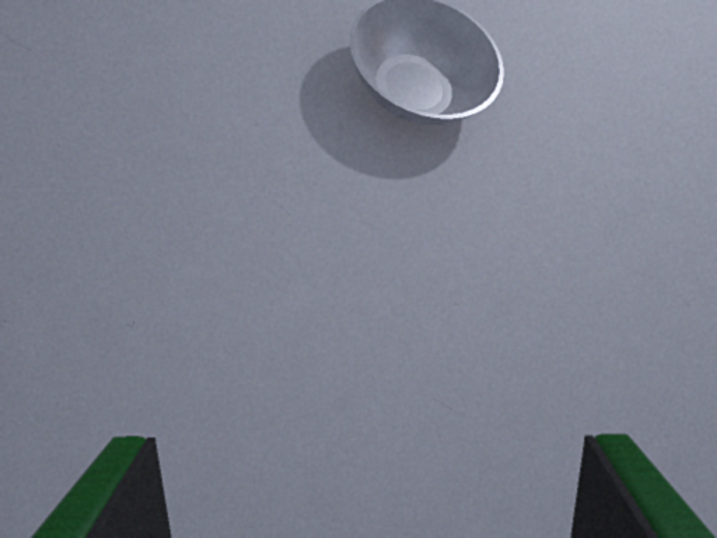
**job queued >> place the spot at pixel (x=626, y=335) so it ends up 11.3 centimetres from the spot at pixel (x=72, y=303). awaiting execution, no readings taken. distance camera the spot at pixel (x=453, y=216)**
40.2 centimetres.

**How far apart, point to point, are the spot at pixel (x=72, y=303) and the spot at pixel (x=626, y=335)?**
37.1 centimetres.

